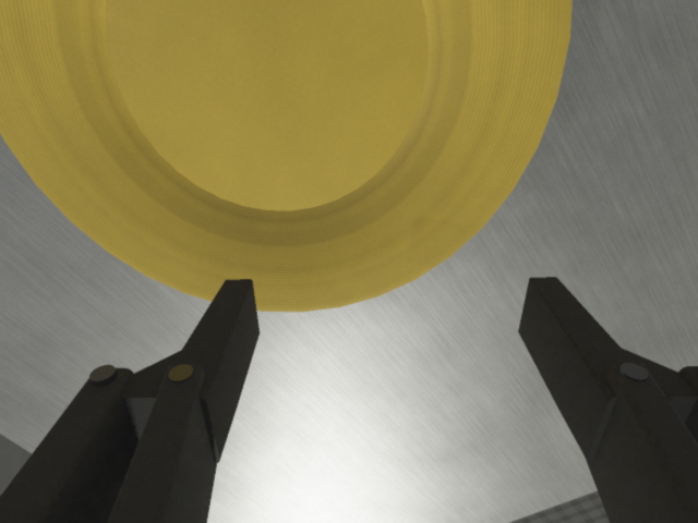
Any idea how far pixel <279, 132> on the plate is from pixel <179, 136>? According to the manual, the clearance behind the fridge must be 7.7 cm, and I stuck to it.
3.9 cm.
